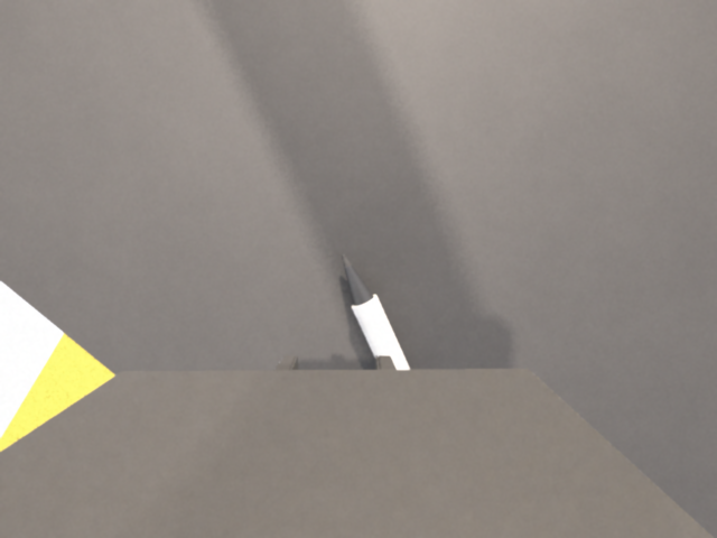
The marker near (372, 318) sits 0.181 m from the camera.
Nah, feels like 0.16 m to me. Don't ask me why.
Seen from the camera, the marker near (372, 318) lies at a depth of 0.181 m.
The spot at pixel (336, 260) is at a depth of 0.192 m.
